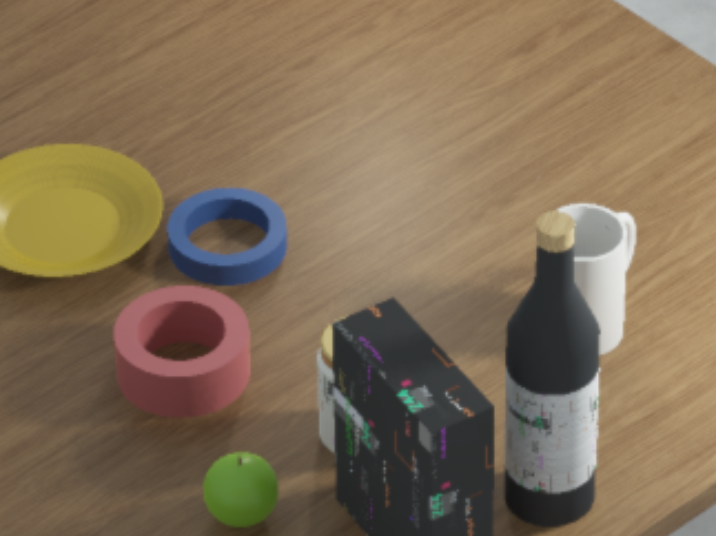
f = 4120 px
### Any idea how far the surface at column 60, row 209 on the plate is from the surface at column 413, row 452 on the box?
About 0.6m.

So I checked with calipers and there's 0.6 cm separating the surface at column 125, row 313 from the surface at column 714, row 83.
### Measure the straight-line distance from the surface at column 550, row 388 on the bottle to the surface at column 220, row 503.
About 0.3m.

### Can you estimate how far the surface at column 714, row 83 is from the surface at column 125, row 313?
0.6 cm can't be right. It looks like about 0.6m.

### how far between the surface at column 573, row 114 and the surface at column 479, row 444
About 0.6m.

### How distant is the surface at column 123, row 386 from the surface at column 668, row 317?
About 0.5m.

